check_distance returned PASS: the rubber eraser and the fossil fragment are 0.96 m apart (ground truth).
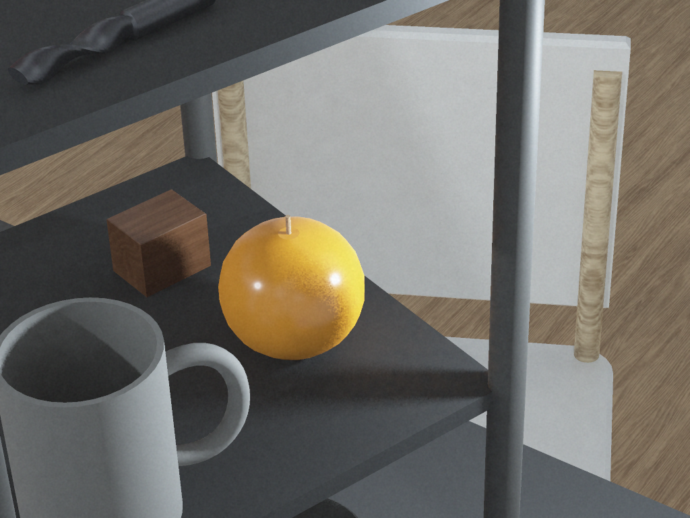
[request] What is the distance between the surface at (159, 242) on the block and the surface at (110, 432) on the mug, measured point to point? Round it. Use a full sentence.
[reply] The straight-line distance between the surface at (159, 242) on the block and the surface at (110, 432) on the mug is 0.21 m.
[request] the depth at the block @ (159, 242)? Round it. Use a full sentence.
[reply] Seen from the camera, the block @ (159, 242) lies at a depth of 0.89 m.
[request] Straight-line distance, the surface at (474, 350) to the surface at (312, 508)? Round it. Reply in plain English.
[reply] Straight-line distance, the surface at (474, 350) to the surface at (312, 508): 0.99 m.
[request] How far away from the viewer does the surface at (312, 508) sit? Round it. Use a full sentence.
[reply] Seen from the camera, the surface at (312, 508) lies at a depth of 0.9 m.
